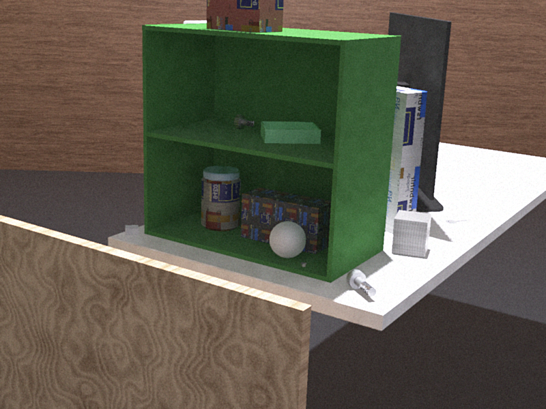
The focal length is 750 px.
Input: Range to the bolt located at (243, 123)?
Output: Approximately 1.49 metres.
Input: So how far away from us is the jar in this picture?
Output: Approximately 1.48 metres.
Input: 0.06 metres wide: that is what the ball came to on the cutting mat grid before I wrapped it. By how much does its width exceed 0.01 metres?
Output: 0.05 metres.
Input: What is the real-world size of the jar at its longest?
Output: Approximately 0.12 metres.
